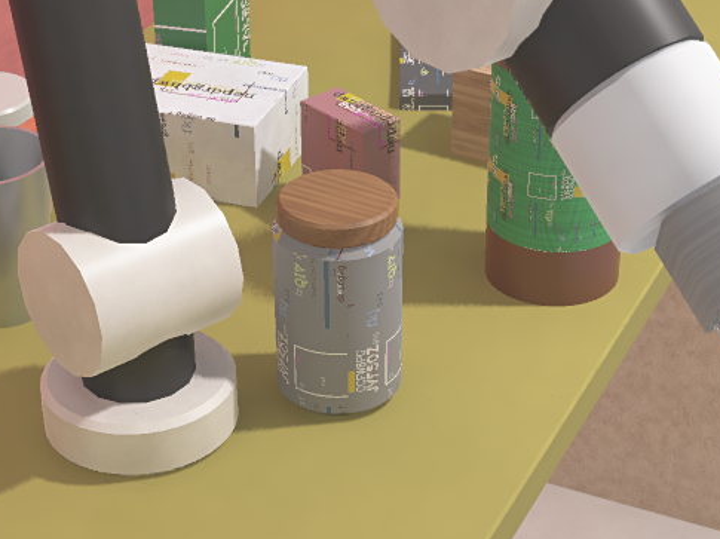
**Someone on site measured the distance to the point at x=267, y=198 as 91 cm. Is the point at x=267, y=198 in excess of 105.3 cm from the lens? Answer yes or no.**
No

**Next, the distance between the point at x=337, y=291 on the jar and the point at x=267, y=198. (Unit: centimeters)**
20.8 cm

